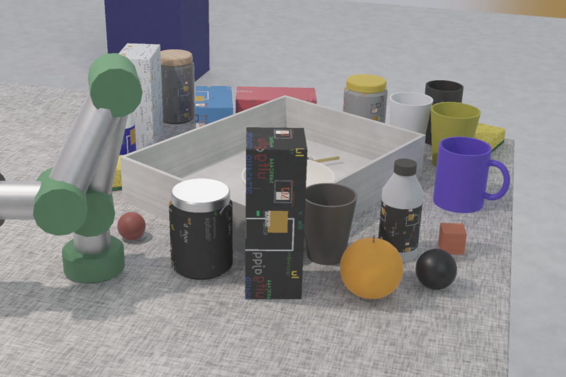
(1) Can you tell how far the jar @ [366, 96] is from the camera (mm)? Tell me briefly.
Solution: Around 1496 mm.
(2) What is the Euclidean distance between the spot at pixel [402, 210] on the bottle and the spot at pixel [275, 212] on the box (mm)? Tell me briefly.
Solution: I'd say 202 mm.
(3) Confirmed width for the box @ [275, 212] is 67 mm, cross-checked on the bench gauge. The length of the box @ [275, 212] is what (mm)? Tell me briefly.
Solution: 206 mm.
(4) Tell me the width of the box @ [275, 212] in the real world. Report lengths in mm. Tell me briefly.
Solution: Using the given value, 67 mm.
